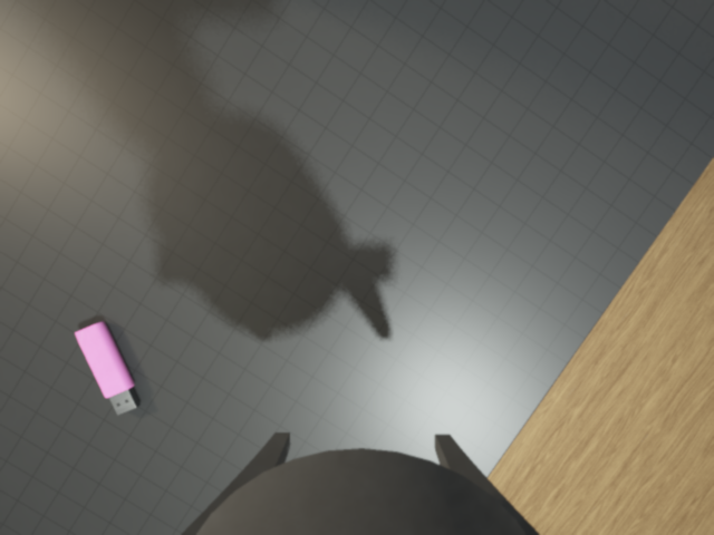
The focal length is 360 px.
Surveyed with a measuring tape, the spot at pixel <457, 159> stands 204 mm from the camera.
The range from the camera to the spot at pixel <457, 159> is 204 mm.
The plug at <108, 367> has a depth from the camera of 203 mm.
